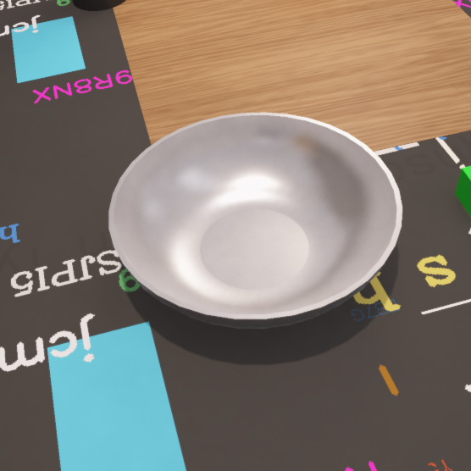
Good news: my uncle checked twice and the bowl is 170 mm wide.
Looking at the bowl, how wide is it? 170 mm
